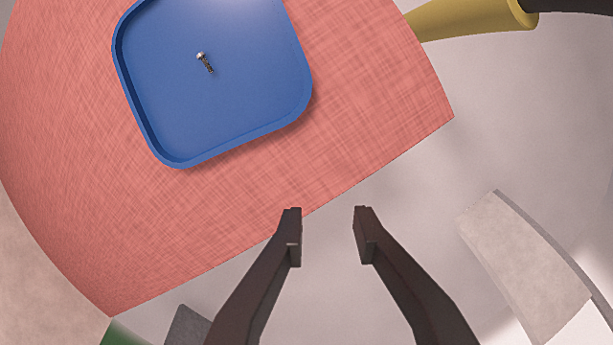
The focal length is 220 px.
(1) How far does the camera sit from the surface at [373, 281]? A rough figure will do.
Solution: About 142 centimetres
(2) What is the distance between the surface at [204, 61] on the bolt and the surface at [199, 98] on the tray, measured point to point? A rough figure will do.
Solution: About 4 centimetres
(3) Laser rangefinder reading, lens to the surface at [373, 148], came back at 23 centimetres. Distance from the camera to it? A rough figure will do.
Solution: 23 centimetres
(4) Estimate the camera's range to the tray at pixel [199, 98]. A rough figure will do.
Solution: About 20 centimetres
